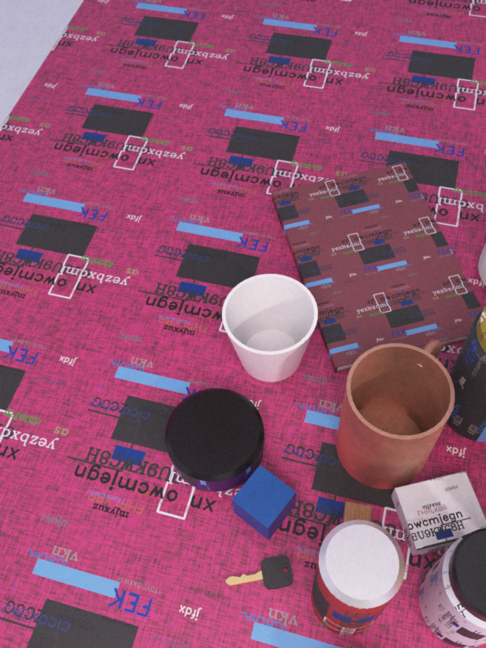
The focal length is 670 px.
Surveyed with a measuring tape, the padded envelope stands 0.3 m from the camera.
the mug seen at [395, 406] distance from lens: 0.604 m
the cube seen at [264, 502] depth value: 0.536 m
